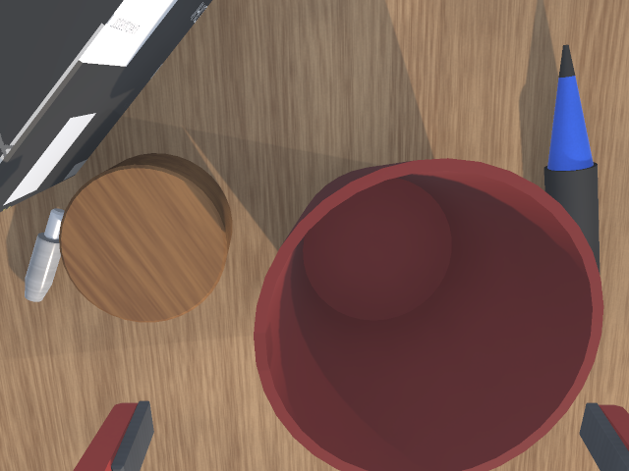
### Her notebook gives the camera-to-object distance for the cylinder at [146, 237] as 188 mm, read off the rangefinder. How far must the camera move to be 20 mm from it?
168 mm

